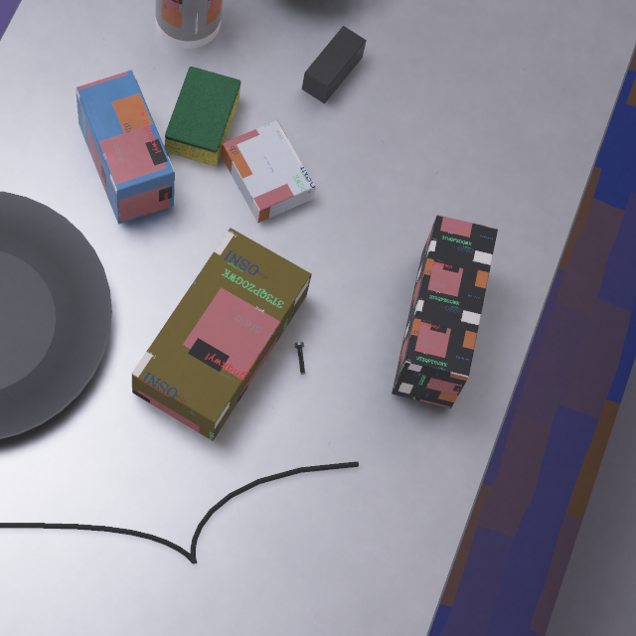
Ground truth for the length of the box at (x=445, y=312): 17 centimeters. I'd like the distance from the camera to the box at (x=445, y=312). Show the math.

Physical size ≈ 17.0 cm (from the question)
Edges: (426, 401), (465, 222)
Size in pixels = √((465 − 426)² + (401 − 222)²) = 183 px
Focal length ≈ 1570 px
Distance from the camera = focal length × physical size ÷ size in pixels = 1570 × 17.0 ÷ 183 = 145.8 cm
